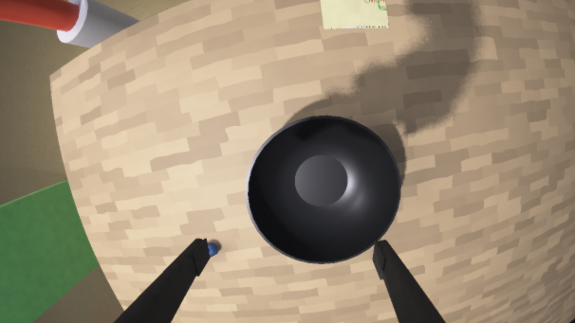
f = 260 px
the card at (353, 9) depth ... 288 millimetres
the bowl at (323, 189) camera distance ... 333 millimetres
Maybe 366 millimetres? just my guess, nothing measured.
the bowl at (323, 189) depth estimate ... 333 millimetres
